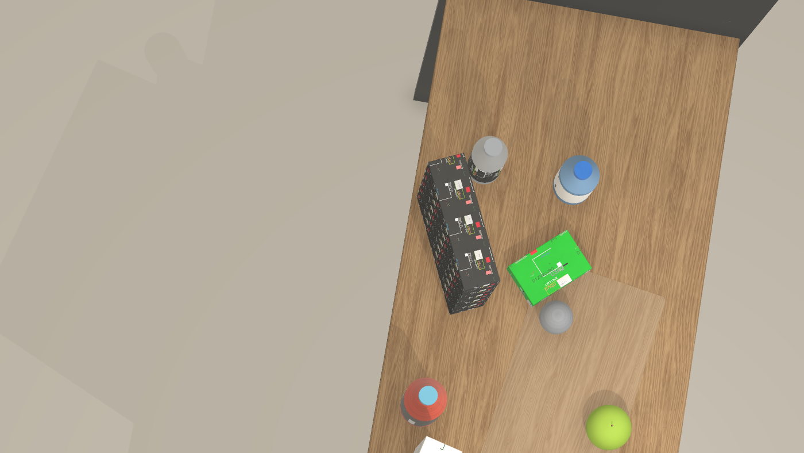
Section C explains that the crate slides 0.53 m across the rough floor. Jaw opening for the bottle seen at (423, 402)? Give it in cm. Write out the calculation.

Depth ≈ 349.1 cm
Edges: (407, 386), (437, 416)
Span in the image = sqrt((437 - 407)^2 + (416 - 386)^2) = 42 px
Focal length ≈ 2180 px
True span = depth * span in the image / focal length = 349.1 * 42 / 2180 = 6.7 cm
